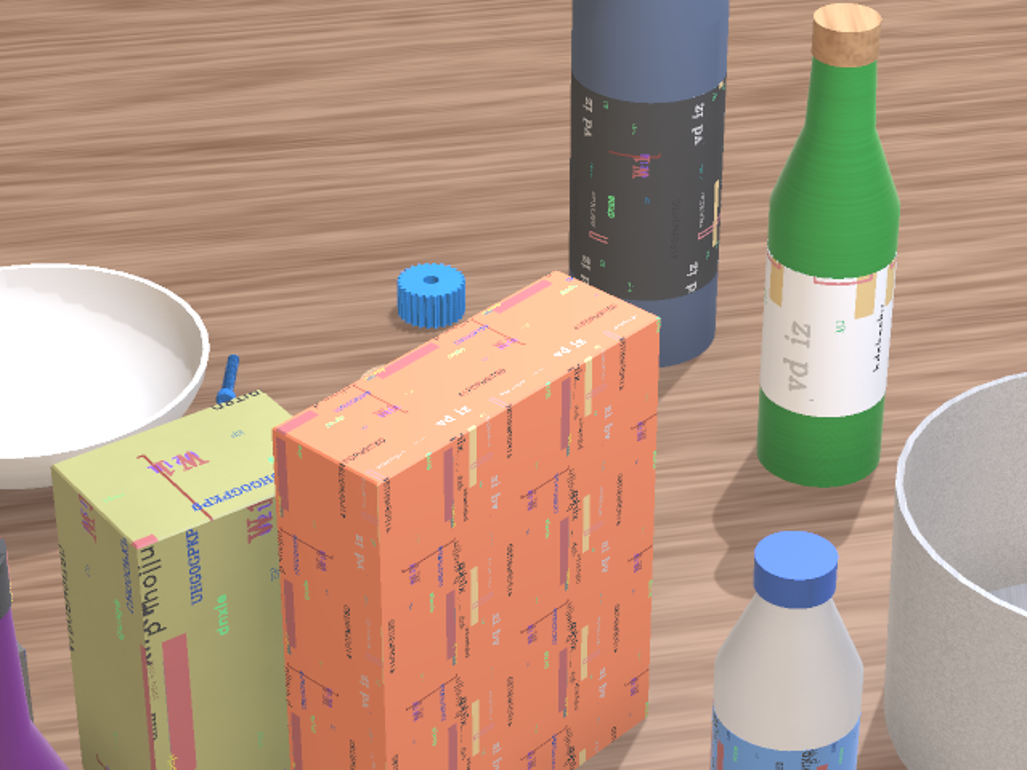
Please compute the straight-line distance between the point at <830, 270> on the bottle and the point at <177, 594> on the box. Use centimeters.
36.8 cm

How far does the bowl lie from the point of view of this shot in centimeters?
143.4 cm

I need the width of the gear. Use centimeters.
3.4 cm

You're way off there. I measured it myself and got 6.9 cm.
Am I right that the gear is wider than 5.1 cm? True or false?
True

